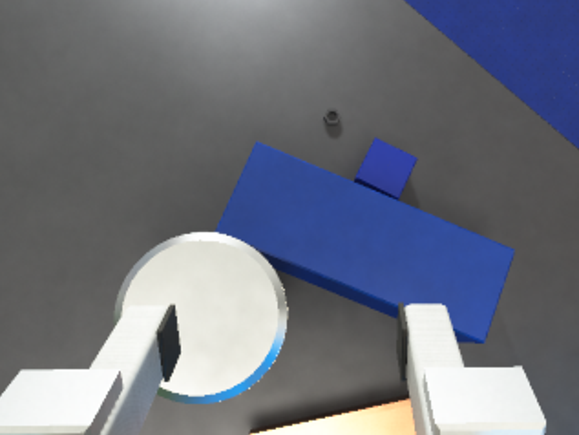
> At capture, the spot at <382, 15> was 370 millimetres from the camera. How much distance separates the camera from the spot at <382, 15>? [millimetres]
370 millimeters
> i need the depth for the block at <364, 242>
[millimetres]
289 millimeters
